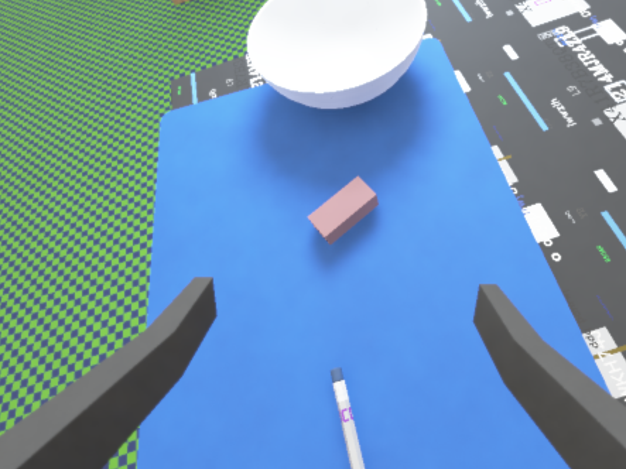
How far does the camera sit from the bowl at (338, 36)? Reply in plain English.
The depth of the bowl at (338, 36) is 408 millimeters.
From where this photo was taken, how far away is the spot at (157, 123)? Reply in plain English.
The range from the camera to the spot at (157, 123) is 1467 millimeters.
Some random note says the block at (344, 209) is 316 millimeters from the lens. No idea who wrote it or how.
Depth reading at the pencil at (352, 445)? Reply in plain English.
Along the camera's viewing axis, the pencil at (352, 445) is 258 millimeters out.
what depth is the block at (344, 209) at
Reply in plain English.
The block at (344, 209) sits 310 millimeters from the camera.
